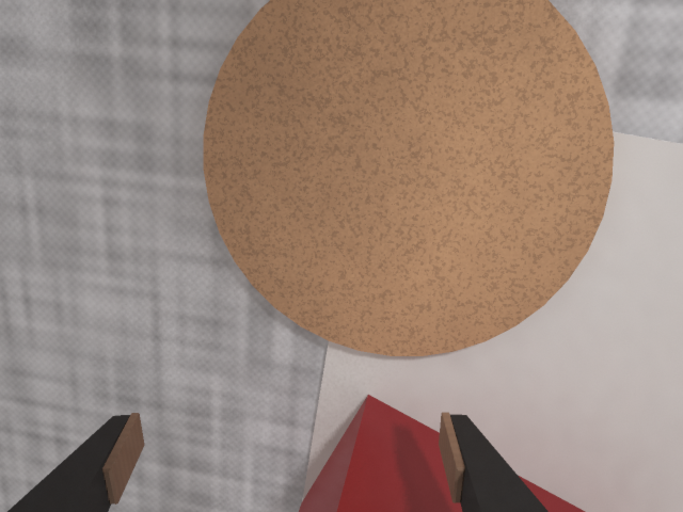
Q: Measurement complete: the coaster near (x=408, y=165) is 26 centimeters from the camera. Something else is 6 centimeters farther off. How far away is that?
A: 32 centimeters
